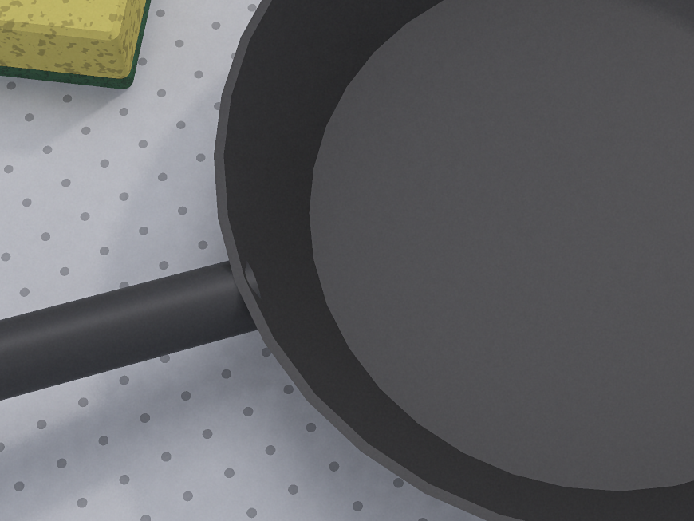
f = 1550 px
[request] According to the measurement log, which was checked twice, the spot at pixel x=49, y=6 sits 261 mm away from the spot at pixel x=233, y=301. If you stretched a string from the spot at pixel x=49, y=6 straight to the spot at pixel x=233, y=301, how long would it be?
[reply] 261 mm
